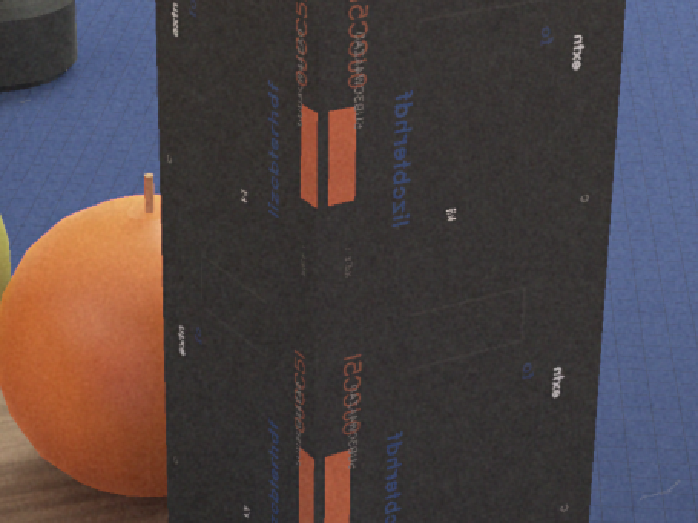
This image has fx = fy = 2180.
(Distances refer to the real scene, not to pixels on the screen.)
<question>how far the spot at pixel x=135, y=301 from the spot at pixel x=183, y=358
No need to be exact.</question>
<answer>0.07 m</answer>
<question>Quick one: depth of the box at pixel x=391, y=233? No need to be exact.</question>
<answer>0.43 m</answer>
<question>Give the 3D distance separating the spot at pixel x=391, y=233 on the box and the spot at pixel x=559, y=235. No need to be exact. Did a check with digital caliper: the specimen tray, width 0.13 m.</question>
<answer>0.04 m</answer>
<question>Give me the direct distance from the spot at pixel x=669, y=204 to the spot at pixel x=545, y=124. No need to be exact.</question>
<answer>0.36 m</answer>
